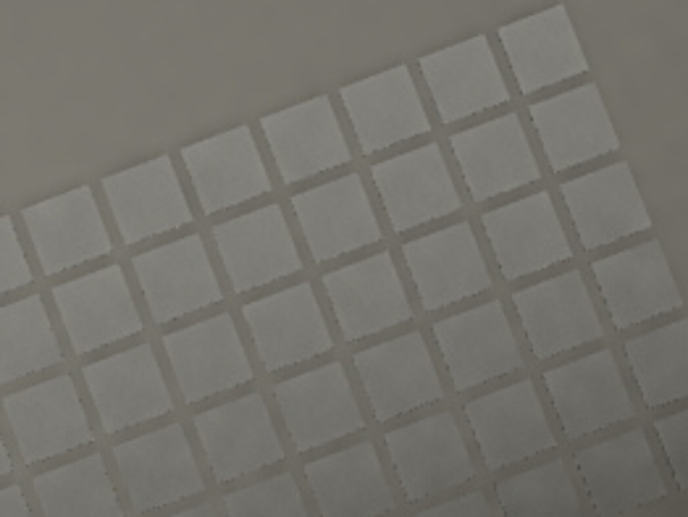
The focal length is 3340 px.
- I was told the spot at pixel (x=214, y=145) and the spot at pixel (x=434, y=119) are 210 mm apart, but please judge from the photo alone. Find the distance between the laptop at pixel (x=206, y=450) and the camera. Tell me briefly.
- 737 mm.
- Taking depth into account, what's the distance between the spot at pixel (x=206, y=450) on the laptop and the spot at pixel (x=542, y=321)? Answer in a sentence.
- The distance is about 80 mm.
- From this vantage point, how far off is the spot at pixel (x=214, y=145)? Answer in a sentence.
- The camera is 746 mm from the spot at pixel (x=214, y=145).
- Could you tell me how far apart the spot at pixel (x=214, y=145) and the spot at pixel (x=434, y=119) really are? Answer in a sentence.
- That's roughly 50 mm.
